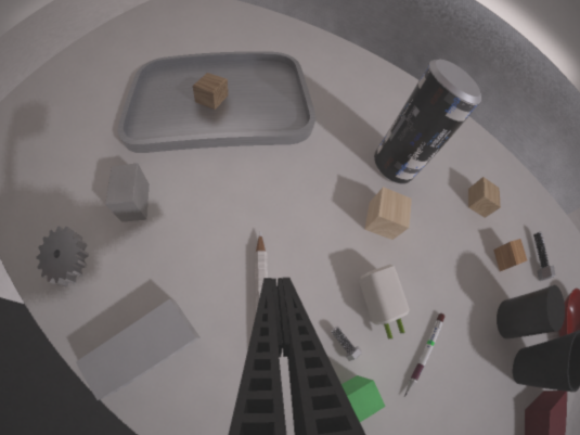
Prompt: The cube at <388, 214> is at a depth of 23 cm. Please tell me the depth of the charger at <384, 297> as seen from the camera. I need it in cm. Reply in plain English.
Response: The scene depth at the charger at <384, 297> is 20 cm.

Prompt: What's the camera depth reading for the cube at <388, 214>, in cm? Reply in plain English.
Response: Relative to the camera, the cube at <388, 214> sits at a depth of 23 cm.

